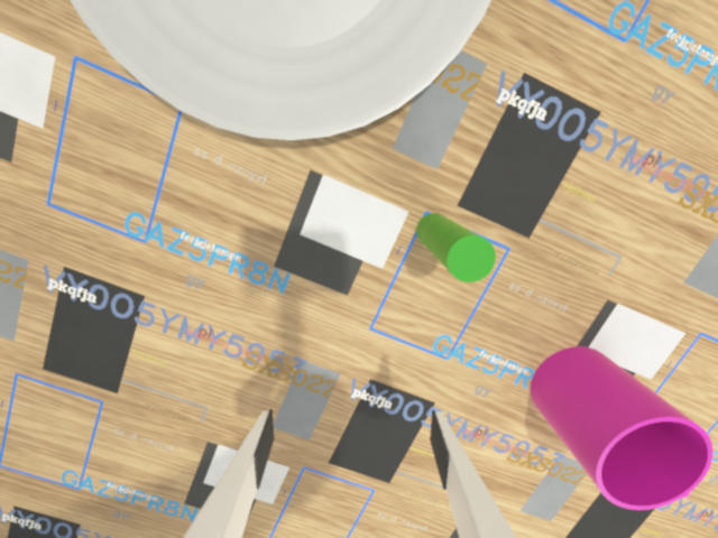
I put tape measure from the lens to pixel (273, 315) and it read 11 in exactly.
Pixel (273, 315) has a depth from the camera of 11 in.
